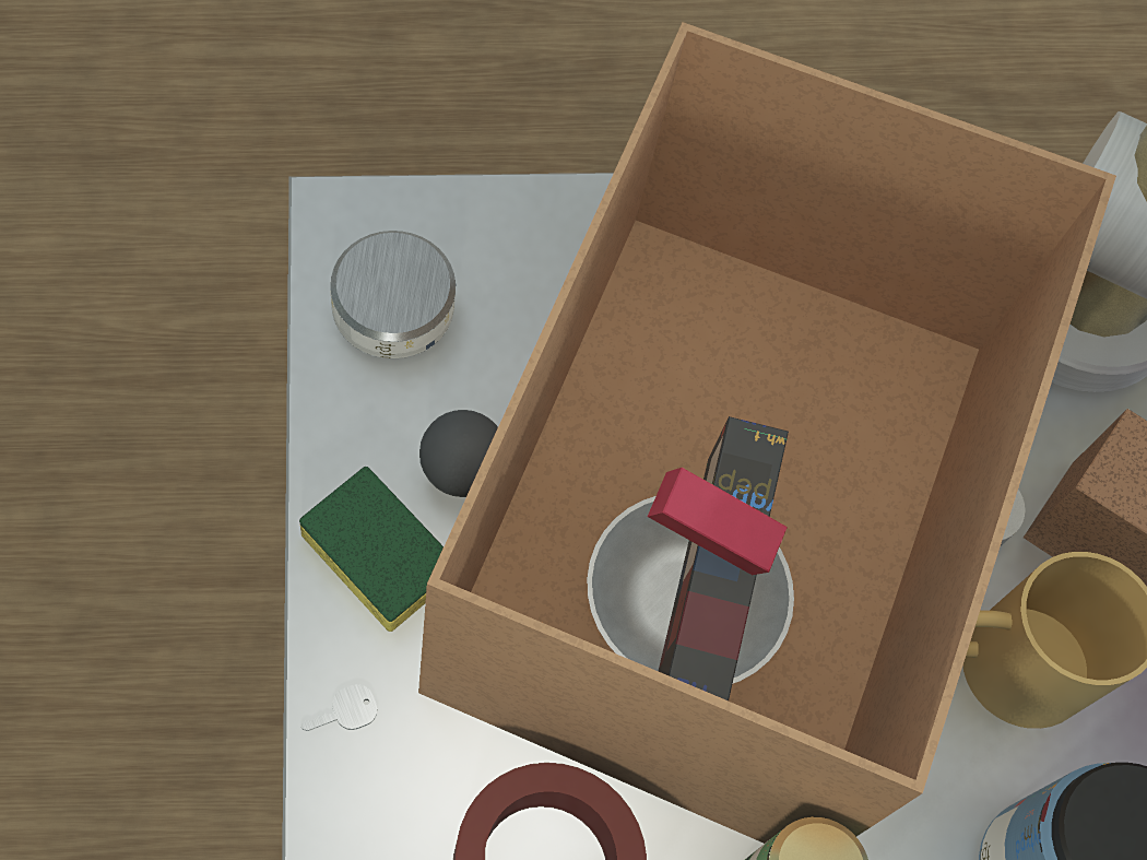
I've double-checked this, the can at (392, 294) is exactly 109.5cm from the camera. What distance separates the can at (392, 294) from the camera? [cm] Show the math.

Depth = 109.5 cm (as stated)
So the depth is 109.5 cm.
